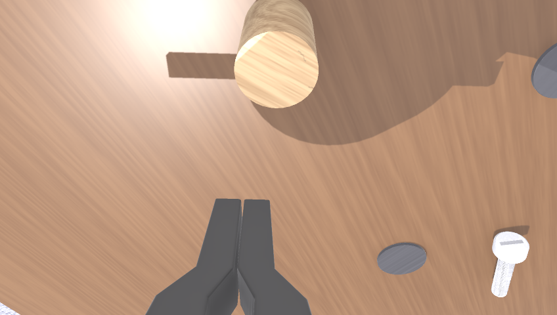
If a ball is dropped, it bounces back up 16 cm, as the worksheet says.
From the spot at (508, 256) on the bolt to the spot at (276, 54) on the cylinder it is 15.6 cm.
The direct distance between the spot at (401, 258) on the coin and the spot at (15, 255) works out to 21 cm.
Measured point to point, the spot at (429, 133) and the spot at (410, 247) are 7.1 cm apart.
